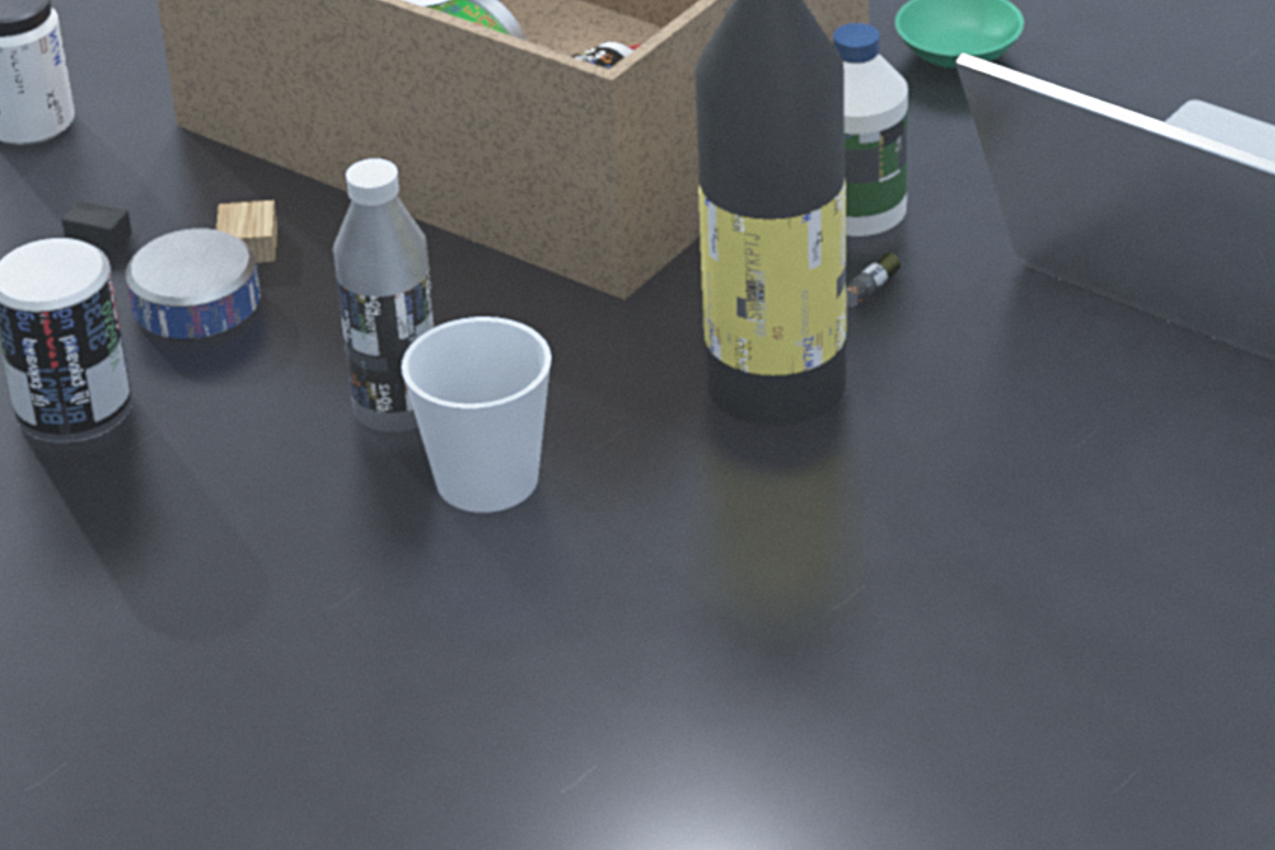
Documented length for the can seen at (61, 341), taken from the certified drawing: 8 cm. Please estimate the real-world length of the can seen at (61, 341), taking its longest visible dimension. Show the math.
True size = 8.0 cm (from the question)
No estimate is needed, so the answer is 8.0 cm.
